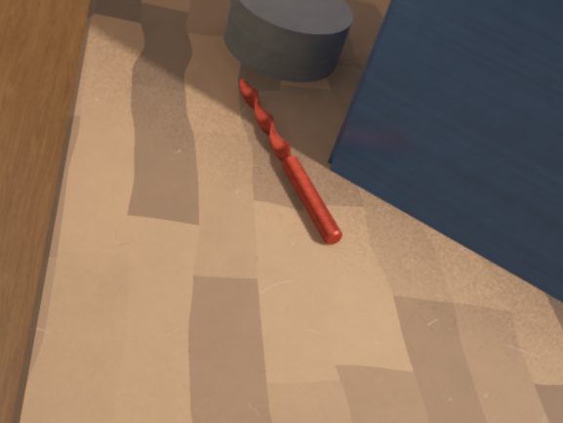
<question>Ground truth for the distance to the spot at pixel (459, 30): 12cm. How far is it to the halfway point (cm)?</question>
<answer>6</answer>
